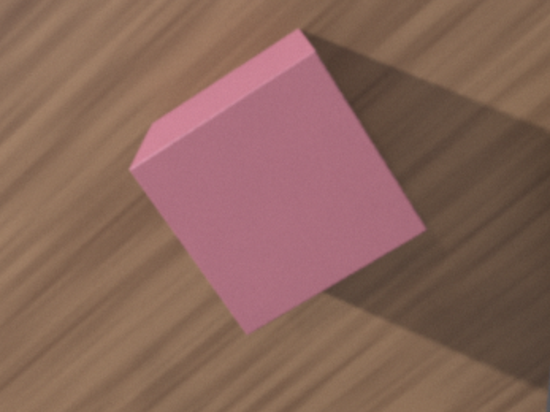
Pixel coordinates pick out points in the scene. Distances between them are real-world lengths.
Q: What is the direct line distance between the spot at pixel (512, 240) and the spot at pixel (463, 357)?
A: 3.9 cm
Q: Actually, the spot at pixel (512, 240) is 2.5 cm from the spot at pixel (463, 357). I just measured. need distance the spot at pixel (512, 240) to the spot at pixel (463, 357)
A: 2.5 cm
